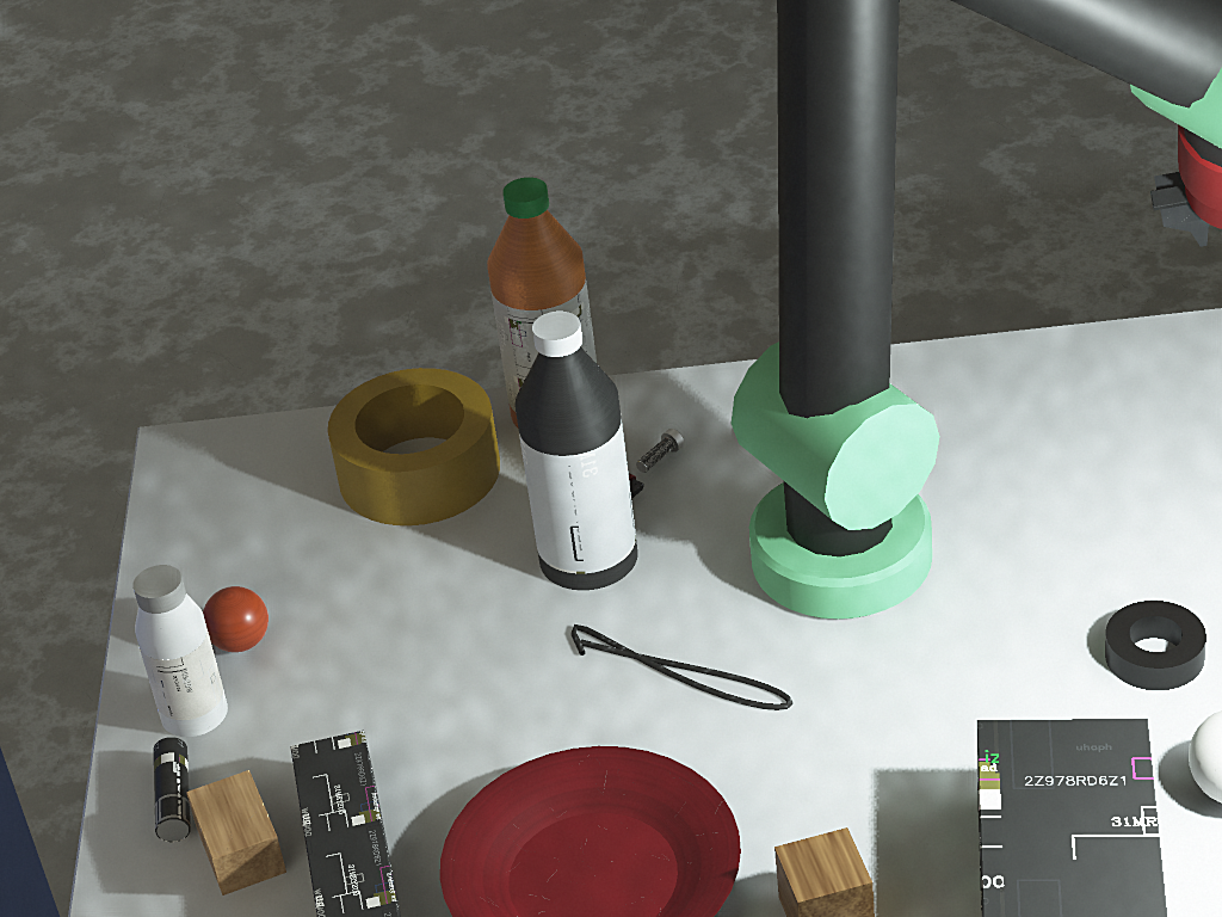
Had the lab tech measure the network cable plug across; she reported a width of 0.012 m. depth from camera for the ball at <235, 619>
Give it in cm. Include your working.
True size ≈ 3.9 cm
Edge pixels: (206, 627), (266, 610)
Size in the image = sqrt((266 - 206)^2 + (627 - 610)^2) = 62 px
Focal length ≈ 2630 px
Distance from the camera = focal length * true size / size in the image = 2630 * 3.9 / 62 = 165.4 cm
